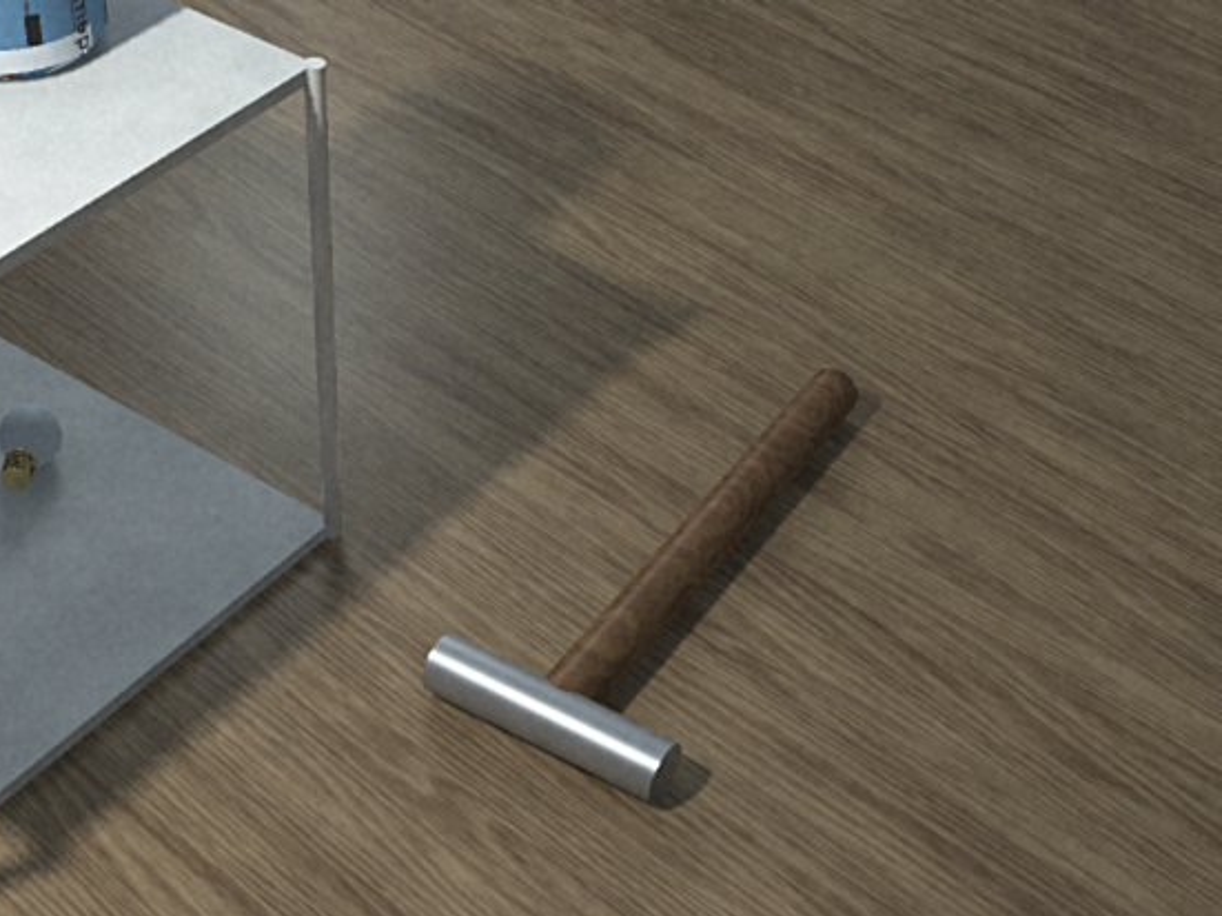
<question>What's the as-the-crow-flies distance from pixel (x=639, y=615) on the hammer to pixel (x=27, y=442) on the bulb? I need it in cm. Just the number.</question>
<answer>29.2</answer>
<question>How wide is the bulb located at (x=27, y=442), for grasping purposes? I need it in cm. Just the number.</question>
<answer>2.6</answer>
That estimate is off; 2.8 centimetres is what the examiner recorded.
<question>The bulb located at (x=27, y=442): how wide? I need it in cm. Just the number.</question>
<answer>2.8</answer>
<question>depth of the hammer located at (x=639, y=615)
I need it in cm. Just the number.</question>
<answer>101.7</answer>
